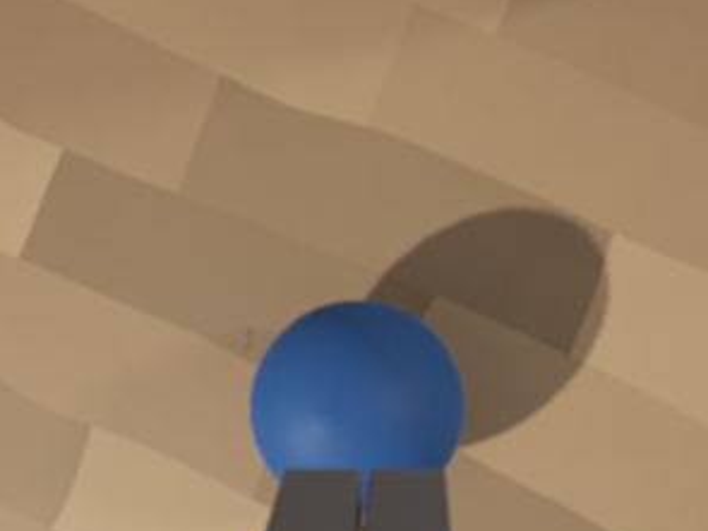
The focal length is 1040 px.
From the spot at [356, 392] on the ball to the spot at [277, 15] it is 8.7 cm.
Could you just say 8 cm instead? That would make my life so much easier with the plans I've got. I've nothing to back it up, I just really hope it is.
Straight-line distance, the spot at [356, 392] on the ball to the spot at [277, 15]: 8.7 cm.
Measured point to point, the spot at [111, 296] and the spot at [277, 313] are 3.8 cm apart.
